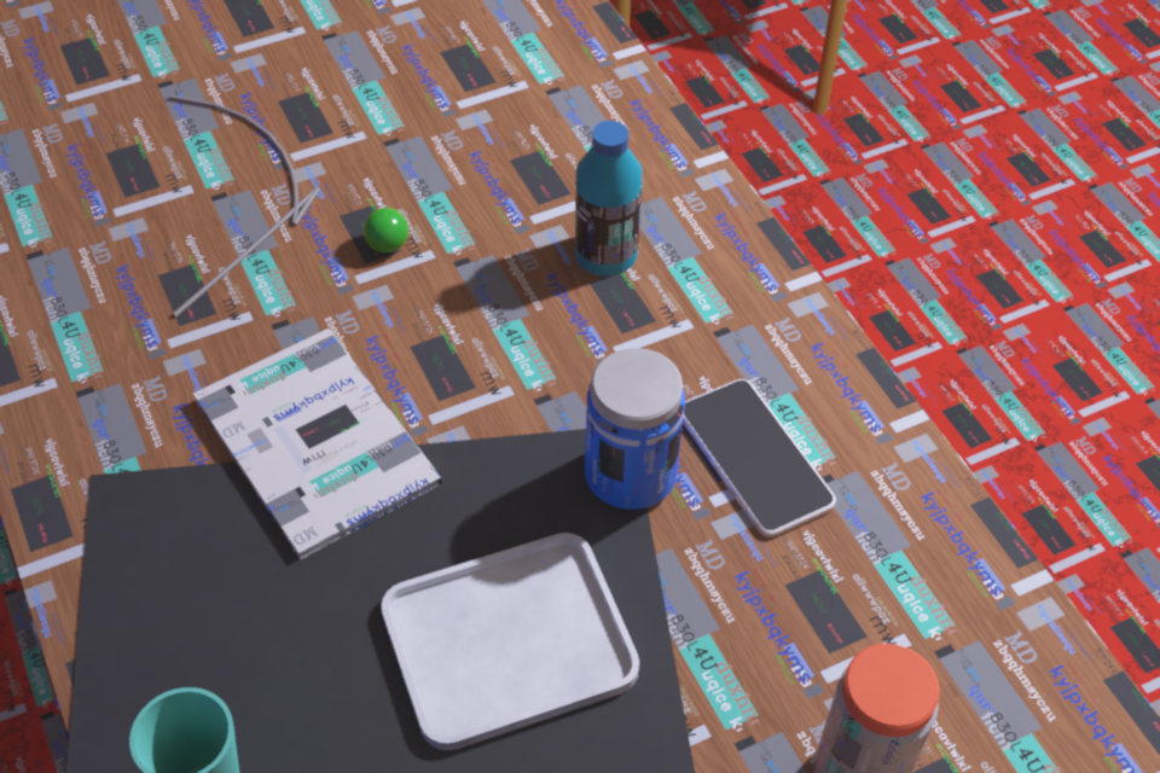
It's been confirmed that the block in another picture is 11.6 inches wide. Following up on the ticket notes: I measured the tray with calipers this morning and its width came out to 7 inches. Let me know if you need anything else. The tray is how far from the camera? 48.8 inches
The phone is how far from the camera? 53.1 inches
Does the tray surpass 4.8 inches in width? Yes
